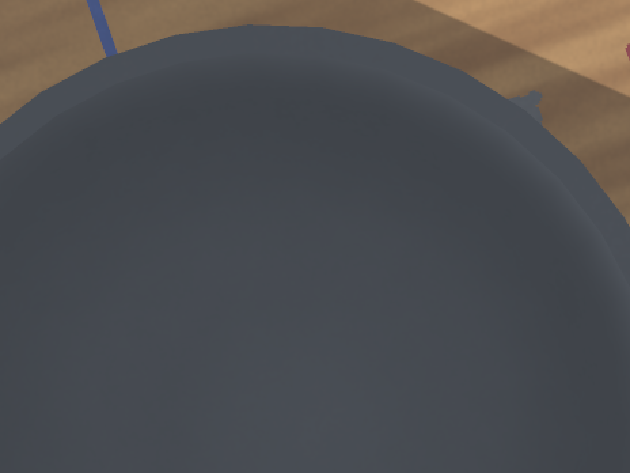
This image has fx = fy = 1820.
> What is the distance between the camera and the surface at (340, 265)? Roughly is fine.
About 22 centimetres.
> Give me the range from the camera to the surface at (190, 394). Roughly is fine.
About 23 centimetres.
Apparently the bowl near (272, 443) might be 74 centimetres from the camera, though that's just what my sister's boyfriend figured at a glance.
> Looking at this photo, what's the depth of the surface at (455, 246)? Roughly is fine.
About 22 centimetres.
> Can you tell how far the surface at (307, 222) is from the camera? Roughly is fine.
About 22 centimetres.
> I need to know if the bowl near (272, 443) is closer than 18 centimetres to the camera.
No.
